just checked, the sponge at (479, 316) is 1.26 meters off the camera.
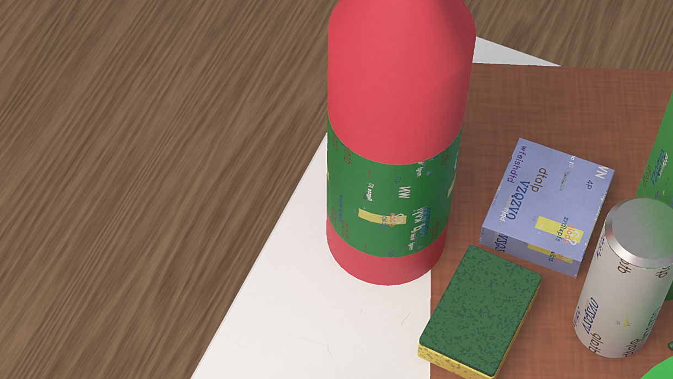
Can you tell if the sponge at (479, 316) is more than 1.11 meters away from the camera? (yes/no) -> Yes
